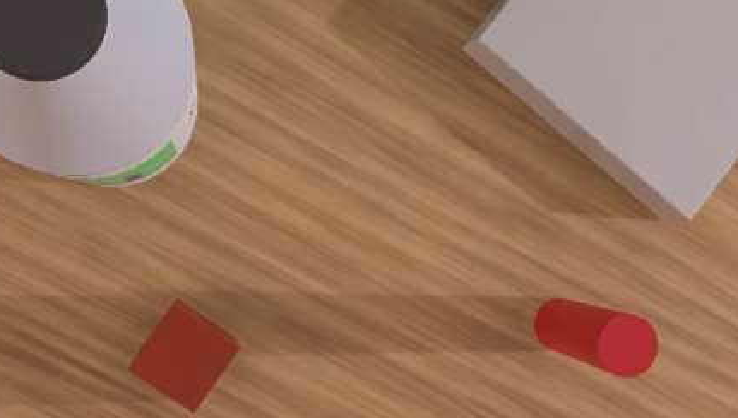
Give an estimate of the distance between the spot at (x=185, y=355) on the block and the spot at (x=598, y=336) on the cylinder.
15.5 centimetres

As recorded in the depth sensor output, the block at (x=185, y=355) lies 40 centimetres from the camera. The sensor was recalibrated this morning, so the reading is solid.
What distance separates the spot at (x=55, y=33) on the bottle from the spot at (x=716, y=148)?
30.5 centimetres

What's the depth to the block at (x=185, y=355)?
40 centimetres

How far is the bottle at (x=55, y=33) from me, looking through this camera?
22.1 centimetres

